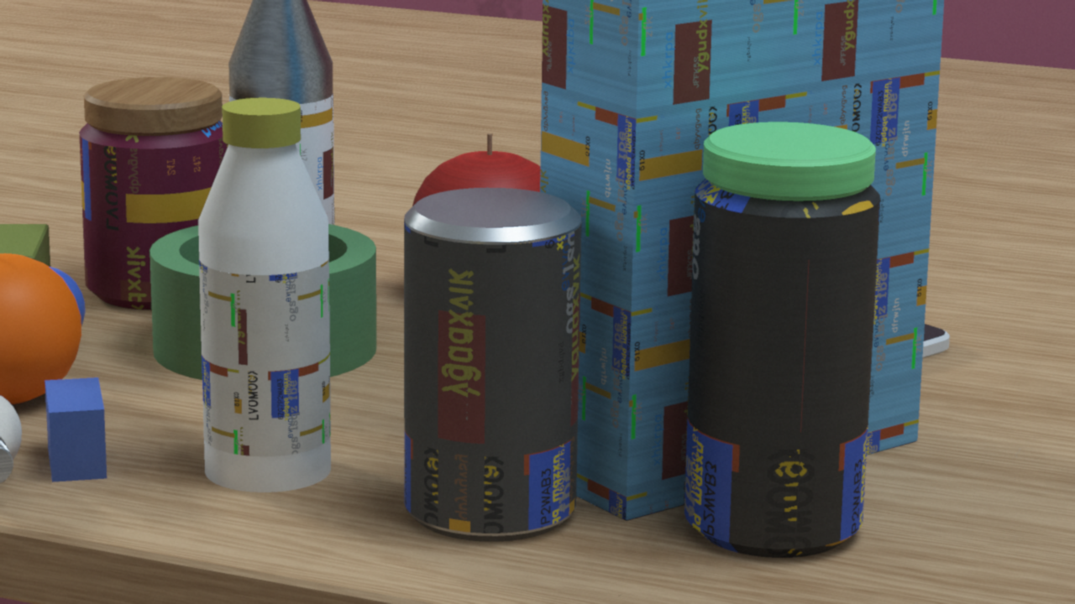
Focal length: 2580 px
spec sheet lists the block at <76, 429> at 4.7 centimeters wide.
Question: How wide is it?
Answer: 4.7 centimeters

